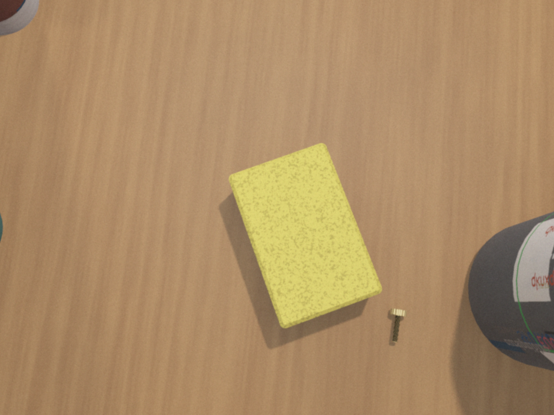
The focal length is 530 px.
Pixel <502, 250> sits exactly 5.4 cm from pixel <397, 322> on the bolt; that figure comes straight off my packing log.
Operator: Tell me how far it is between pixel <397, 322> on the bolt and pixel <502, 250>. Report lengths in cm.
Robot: 5.4 cm
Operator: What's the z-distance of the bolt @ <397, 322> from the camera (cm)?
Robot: about 23.1 cm
